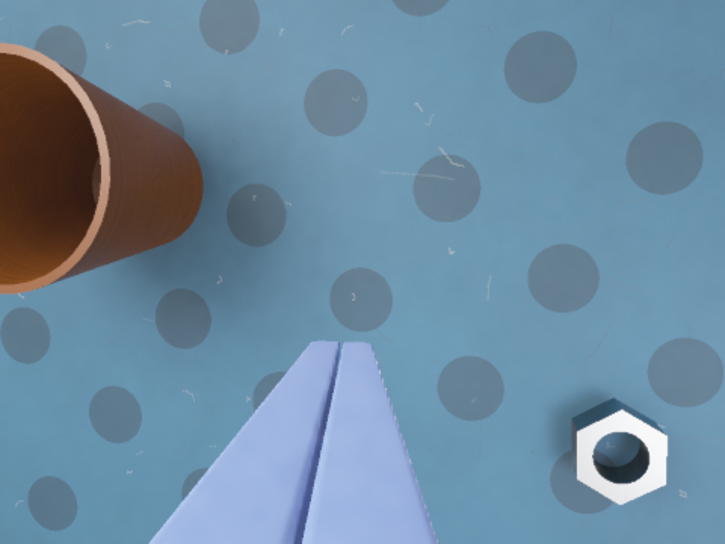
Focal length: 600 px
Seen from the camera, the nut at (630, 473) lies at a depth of 23.3 centimetres.
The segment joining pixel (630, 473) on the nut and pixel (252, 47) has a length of 23.4 centimetres.
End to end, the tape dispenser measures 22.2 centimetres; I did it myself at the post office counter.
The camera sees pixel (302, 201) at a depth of 26.2 centimetres.
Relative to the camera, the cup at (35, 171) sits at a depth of 25.1 centimetres.
